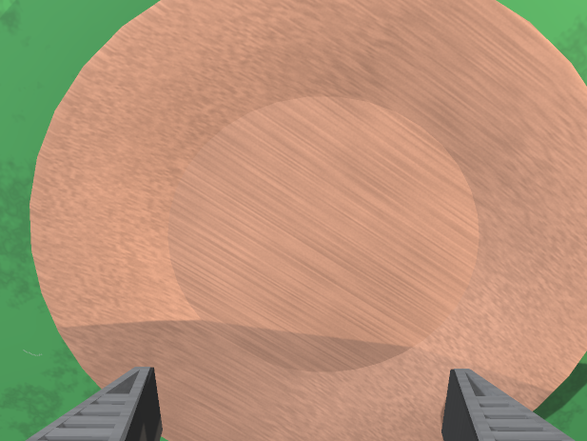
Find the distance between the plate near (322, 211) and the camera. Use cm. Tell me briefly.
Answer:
Estimated at 22.4 cm.
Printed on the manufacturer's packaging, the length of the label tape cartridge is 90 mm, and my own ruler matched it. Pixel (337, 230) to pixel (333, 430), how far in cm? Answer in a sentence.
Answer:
I'd say 9.5 cm.
